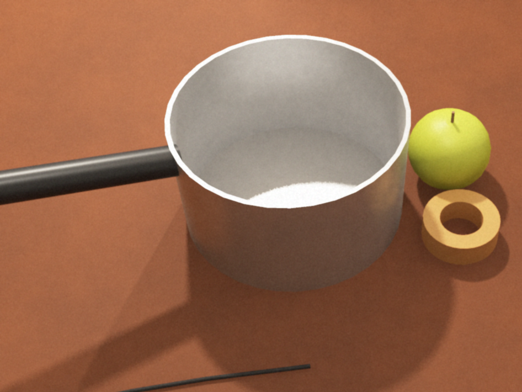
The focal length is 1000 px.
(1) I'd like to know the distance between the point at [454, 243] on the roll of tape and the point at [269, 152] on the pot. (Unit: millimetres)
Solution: About 174 millimetres.
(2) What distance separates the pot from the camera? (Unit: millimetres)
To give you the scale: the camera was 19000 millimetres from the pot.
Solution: About 793 millimetres, going by the photo. Is 19000 millimetres a typo?
